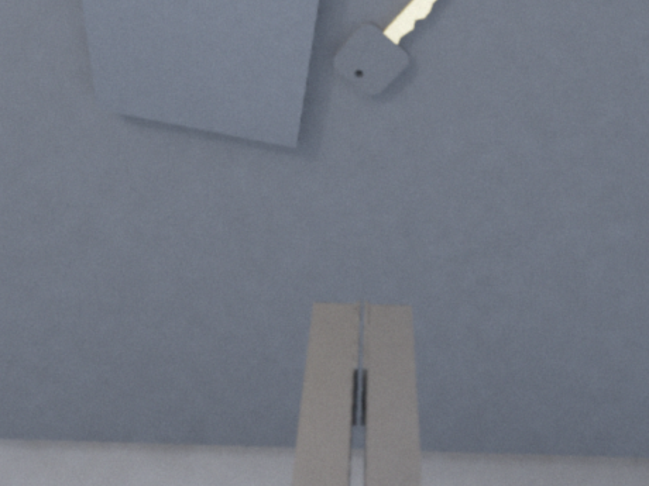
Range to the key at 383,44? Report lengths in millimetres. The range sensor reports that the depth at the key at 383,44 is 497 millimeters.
497
